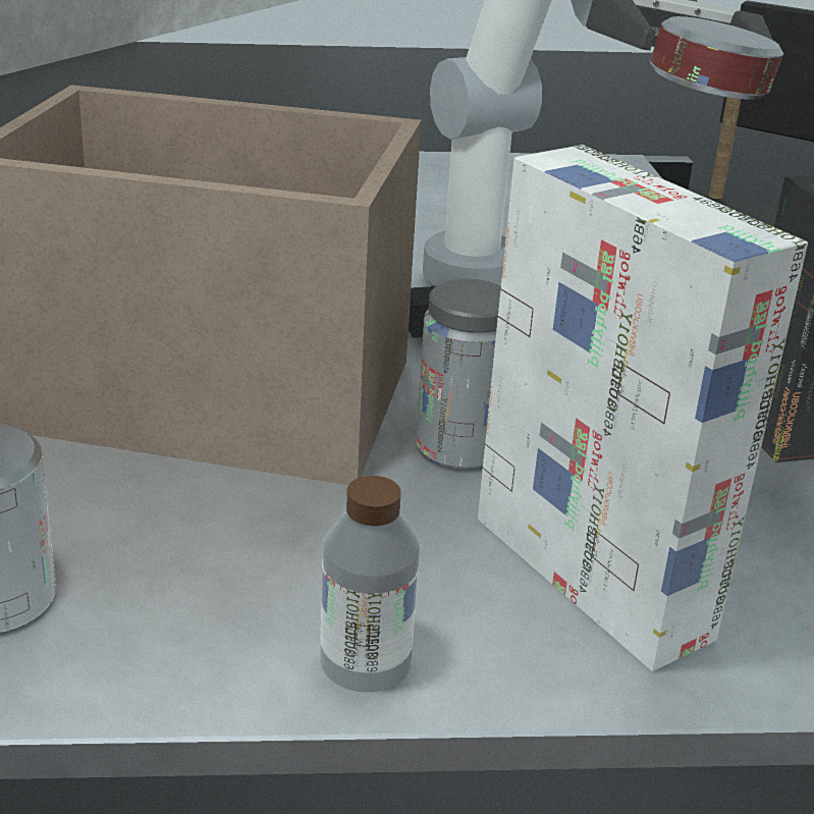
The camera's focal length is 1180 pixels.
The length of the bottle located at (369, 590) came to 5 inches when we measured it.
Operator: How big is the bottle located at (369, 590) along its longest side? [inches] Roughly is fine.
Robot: 5 inches
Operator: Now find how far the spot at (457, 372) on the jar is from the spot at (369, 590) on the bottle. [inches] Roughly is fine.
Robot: 9 inches
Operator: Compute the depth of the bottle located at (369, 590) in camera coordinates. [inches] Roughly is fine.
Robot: 25 inches
